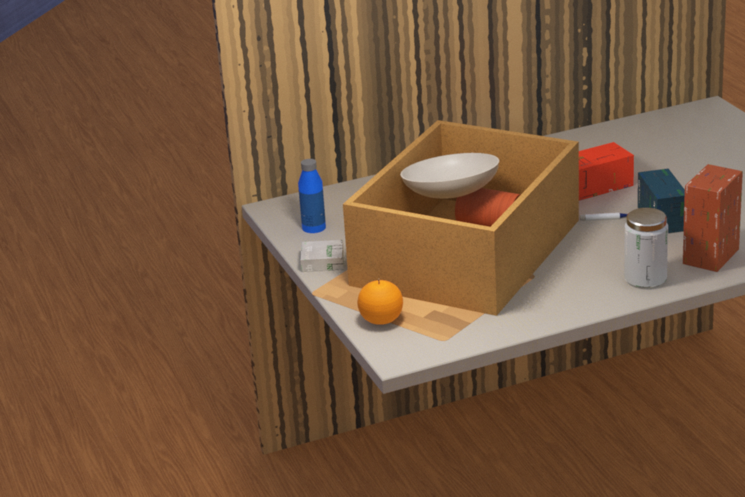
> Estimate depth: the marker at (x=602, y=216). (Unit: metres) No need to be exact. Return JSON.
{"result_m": 3.3}
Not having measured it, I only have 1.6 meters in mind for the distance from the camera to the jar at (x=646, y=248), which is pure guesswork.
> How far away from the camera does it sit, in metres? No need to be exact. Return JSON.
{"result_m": 3}
